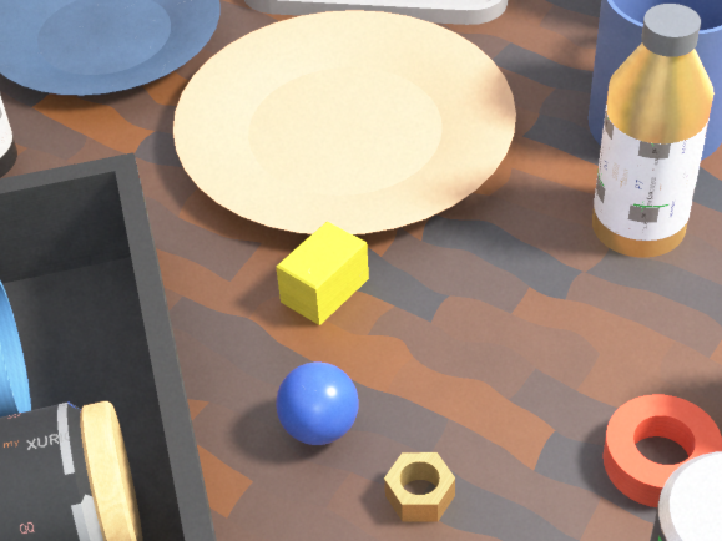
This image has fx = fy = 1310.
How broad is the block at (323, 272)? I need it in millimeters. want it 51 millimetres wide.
roughly 42 millimetres
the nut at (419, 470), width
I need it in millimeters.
roughly 35 millimetres
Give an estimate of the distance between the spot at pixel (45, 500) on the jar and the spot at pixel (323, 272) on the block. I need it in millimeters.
roughly 225 millimetres
